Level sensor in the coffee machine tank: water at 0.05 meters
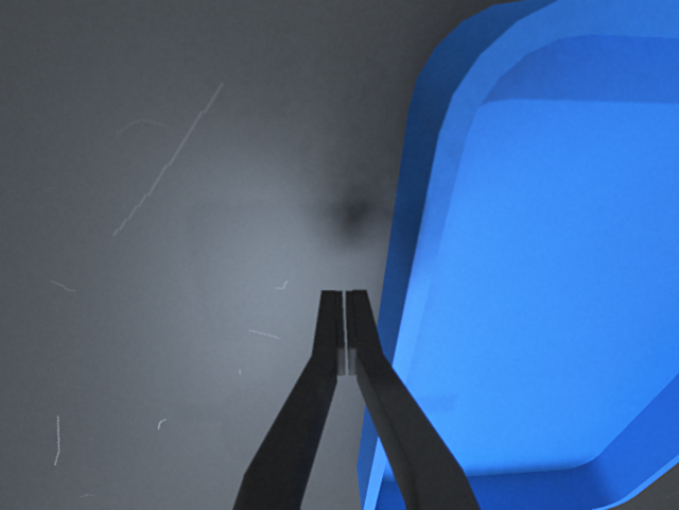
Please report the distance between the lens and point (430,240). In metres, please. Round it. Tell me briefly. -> The camera is 0.1 meters from point (430,240).
